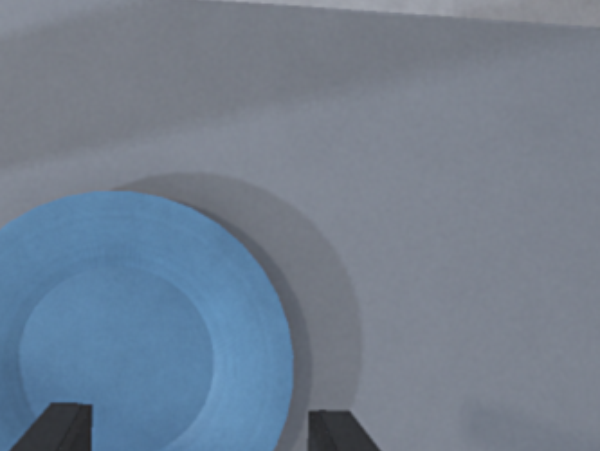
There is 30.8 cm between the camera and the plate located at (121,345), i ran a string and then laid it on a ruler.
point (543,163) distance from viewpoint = 33.3 cm
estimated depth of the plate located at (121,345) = 30.8 cm
